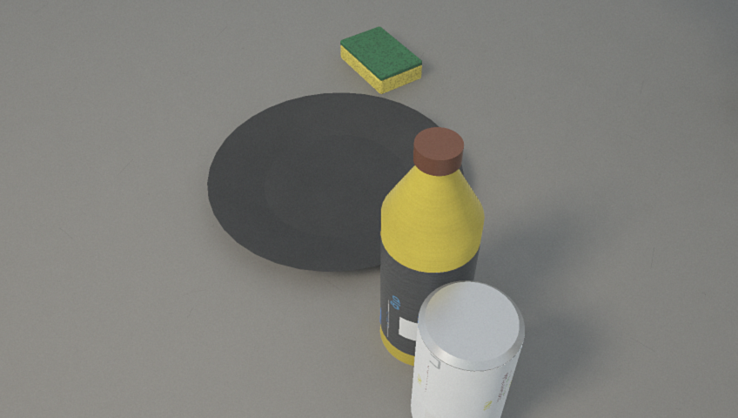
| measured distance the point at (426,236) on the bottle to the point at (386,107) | 328mm |
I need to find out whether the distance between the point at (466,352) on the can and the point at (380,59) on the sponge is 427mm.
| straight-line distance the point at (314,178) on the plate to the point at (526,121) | 245mm |
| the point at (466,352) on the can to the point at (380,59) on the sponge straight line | 455mm |
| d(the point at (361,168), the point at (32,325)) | 328mm |
